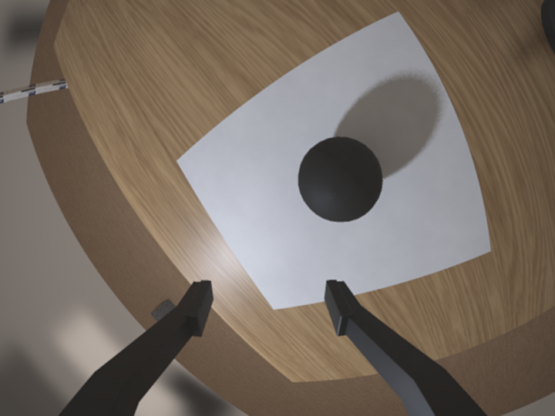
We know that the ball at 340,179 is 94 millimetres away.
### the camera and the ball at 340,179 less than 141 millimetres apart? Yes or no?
yes

